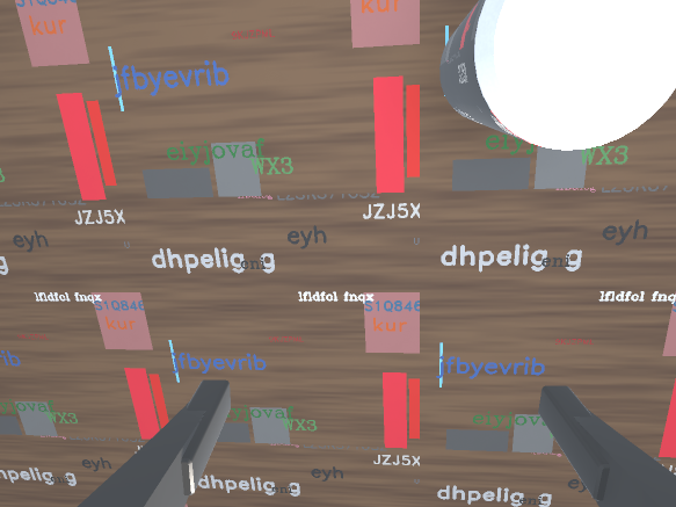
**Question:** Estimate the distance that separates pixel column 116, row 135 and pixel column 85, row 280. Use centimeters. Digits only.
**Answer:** 10.1

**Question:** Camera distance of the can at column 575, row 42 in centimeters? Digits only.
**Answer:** 10.8

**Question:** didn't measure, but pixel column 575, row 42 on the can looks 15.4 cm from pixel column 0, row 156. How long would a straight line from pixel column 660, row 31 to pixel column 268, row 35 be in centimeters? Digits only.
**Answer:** 18.9

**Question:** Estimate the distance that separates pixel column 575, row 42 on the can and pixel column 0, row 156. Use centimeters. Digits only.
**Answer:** 31.8

